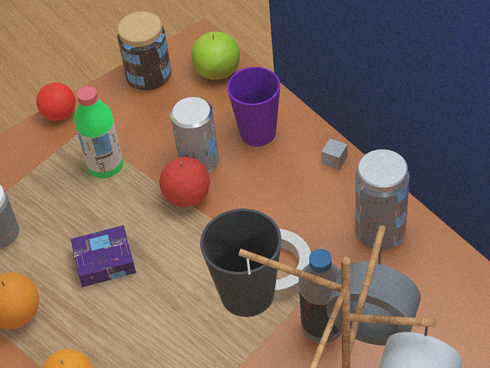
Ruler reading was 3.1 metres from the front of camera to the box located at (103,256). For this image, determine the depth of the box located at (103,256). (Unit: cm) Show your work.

Distance = 310.0 cm (as stated)
Answer: 310.0 cm
